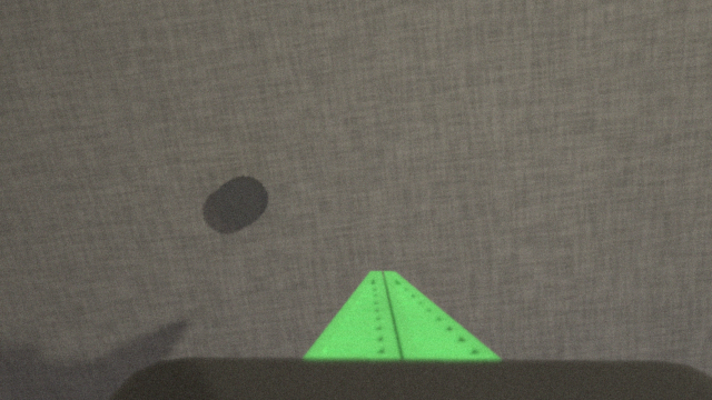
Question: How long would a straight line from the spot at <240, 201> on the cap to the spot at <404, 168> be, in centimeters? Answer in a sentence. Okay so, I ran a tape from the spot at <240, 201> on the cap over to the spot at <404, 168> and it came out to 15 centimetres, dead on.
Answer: No need to estimate: it's 15 centimetres.

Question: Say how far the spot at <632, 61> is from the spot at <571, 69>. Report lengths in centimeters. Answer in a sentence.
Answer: It comes to 5.2 centimetres.

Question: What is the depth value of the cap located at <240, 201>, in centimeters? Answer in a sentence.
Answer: The depth is 33.1 centimetres.

